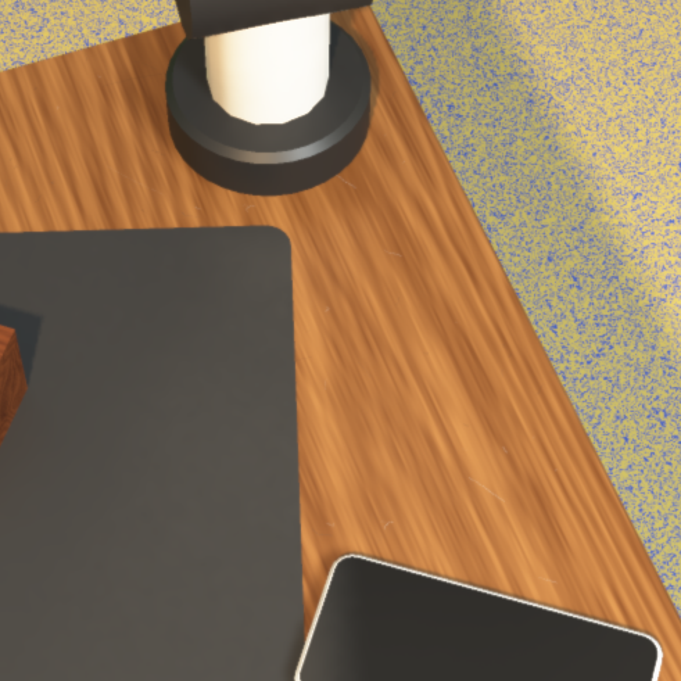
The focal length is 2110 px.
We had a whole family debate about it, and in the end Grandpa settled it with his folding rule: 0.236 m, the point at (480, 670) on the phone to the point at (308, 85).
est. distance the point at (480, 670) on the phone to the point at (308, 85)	0.236 m
